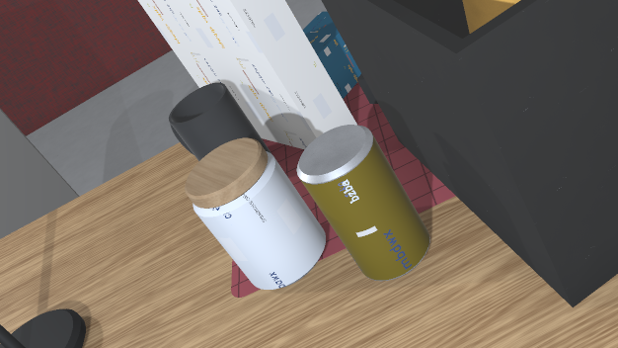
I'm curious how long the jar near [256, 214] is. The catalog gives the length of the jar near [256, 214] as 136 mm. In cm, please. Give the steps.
True size ≈ 13.6 cm (your figure)
There's nothing to calculate: the length is 13.6 cm.
